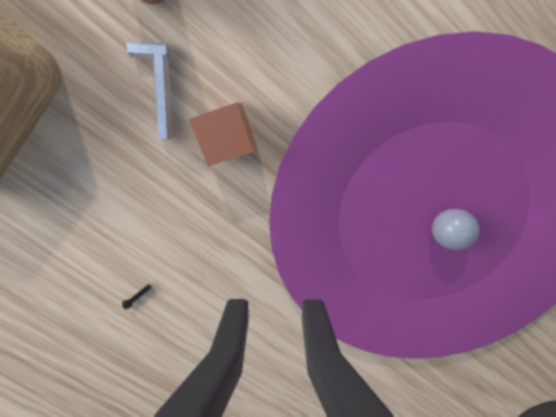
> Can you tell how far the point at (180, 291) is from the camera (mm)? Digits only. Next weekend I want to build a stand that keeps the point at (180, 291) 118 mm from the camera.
260
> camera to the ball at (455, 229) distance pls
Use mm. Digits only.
208
